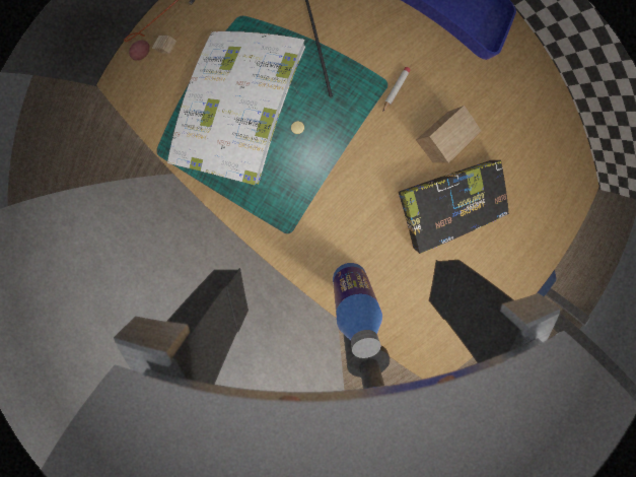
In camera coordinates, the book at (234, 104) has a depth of 0.261 meters.
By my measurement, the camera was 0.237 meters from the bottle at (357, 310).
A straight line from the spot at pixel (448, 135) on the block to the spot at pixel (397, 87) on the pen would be 0.102 meters long.
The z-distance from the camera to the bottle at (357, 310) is 0.237 meters.
